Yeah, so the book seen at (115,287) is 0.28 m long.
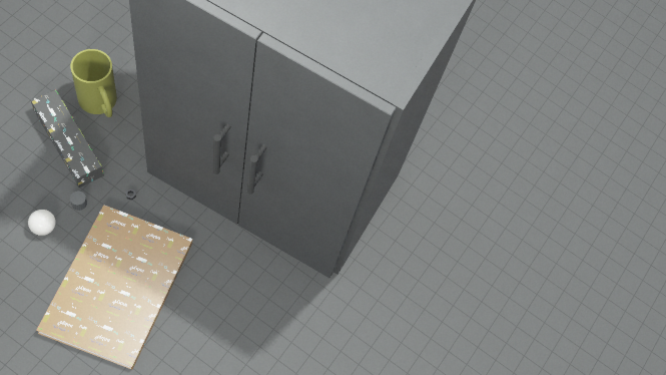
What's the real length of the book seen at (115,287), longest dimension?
I'll go with the given 0.28 m.
